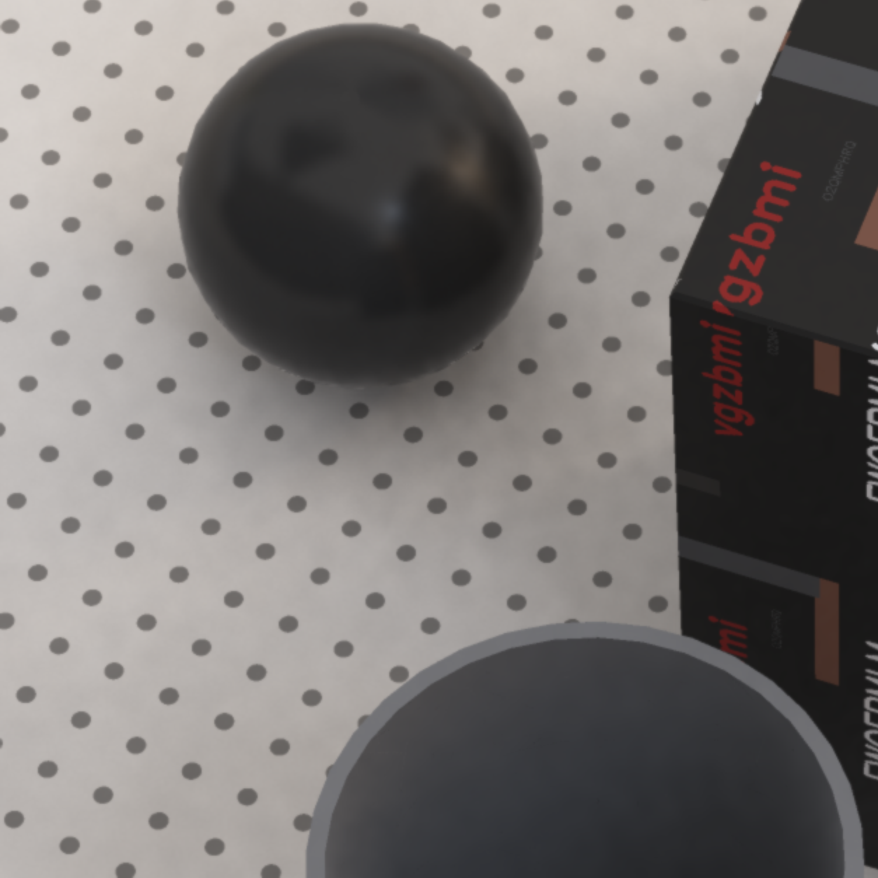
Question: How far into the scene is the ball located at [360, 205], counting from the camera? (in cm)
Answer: Approximately 116.3 centimetres.

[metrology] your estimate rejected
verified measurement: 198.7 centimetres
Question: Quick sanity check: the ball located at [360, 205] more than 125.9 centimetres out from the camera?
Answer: Yep.

